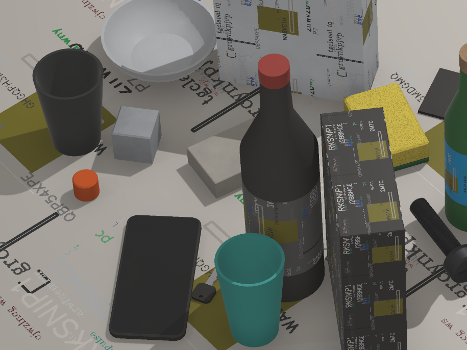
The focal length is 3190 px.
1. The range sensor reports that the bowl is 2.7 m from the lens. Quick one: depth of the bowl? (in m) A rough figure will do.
2.7 m
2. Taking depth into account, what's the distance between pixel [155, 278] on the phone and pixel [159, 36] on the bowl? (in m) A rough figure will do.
About 0.3 m
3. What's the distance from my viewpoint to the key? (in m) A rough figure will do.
About 2.5 m
